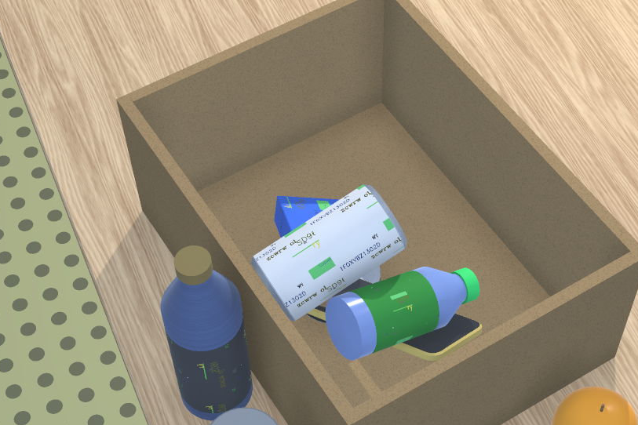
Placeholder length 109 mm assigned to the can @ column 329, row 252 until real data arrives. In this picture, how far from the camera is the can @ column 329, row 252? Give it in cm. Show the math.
Physical size ≈ 12.1 cm
Edges: (269, 291), (390, 211)
Size in the image = sqrt((390 - 269)^2 + (291 - 211)^2) = 145 px
Focal length ≈ 1250 px
Distance from the camera = focal length * physical size / size in the image = 1250 * 12.1 / 145 = 104.3 cm
